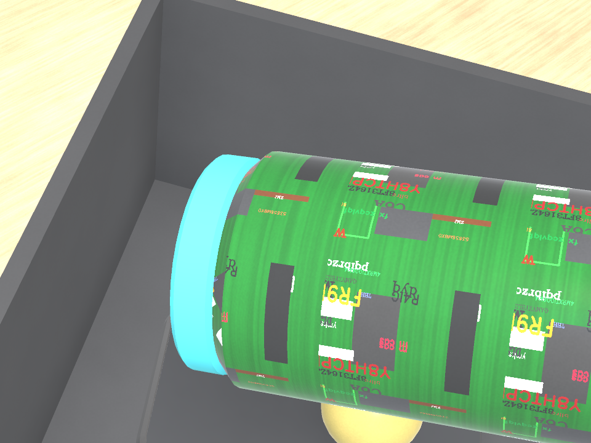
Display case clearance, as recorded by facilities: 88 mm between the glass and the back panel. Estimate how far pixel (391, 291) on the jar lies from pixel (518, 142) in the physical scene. Just about 148 mm.
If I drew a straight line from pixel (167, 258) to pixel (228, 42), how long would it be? Approximately 109 mm.
